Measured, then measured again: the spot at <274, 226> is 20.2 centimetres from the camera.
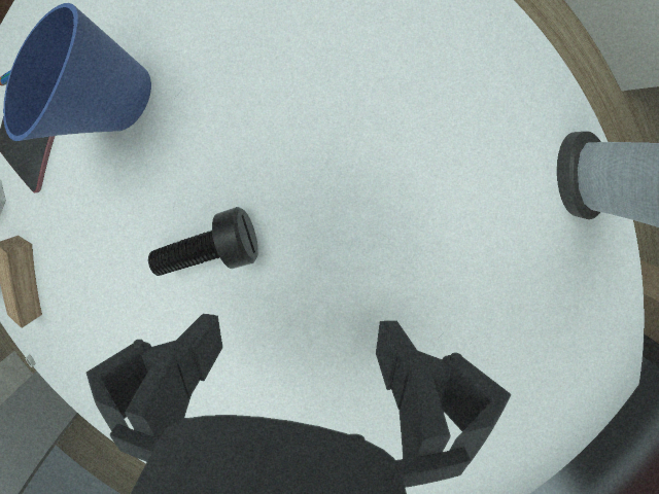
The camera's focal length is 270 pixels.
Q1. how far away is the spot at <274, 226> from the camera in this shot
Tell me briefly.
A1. It's 20.2 centimetres, as stated.

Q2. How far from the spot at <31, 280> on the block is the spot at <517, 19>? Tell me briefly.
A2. Straight line: 66.1 centimetres.

